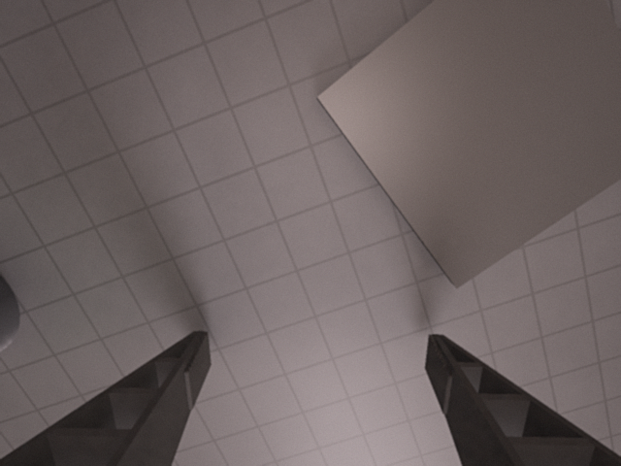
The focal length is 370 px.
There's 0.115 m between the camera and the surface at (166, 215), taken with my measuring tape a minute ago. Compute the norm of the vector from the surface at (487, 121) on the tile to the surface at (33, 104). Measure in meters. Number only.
0.126
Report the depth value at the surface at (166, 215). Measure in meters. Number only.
0.115
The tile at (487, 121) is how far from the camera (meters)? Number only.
0.103
